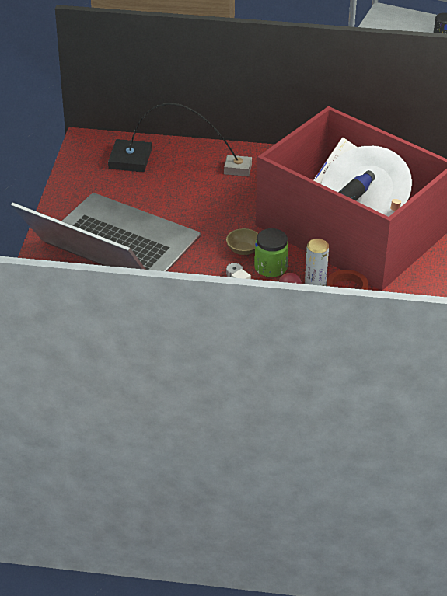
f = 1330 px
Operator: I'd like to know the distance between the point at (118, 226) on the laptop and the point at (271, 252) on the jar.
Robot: 0.44 meters
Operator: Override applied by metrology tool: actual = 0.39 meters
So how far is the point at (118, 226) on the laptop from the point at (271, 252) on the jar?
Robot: 0.39 meters
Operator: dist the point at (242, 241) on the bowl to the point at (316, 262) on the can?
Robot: 0.25 meters
